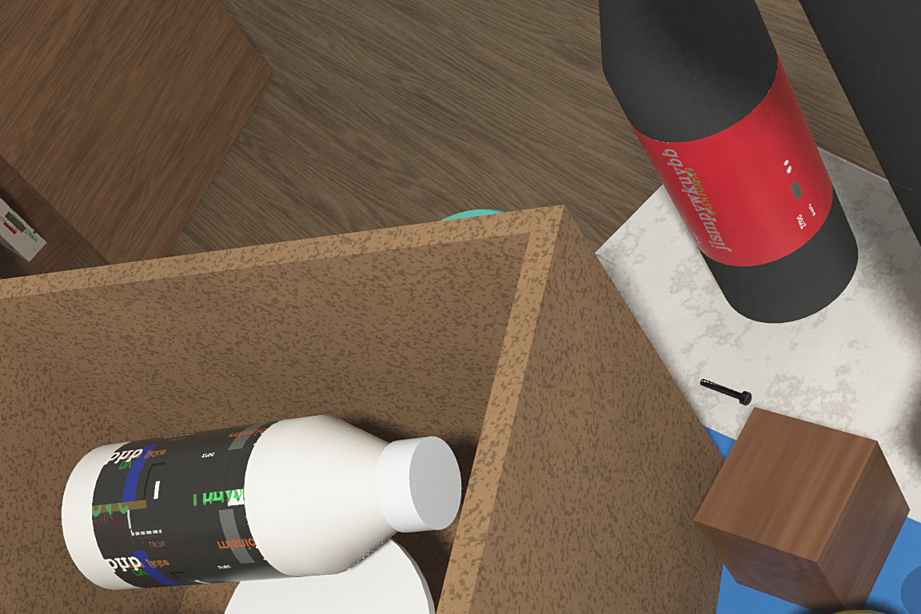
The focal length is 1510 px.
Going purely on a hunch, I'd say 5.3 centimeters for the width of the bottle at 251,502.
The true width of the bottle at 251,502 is 5.2 centimeters.
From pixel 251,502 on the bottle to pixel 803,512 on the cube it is 18.5 centimeters.
